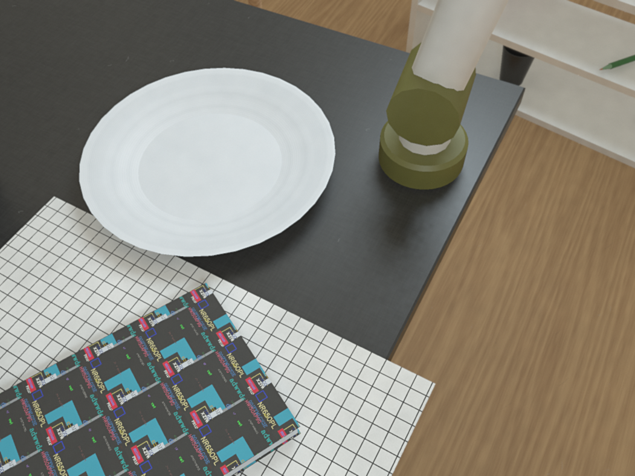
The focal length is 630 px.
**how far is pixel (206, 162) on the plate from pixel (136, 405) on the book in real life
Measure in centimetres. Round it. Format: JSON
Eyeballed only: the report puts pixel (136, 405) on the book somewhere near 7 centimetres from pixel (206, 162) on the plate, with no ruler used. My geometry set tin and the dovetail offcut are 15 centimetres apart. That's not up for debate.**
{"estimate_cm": 28}

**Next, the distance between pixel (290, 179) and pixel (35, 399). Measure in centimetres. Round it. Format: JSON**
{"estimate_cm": 31}

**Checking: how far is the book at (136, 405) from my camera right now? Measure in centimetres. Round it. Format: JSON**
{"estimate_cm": 50}

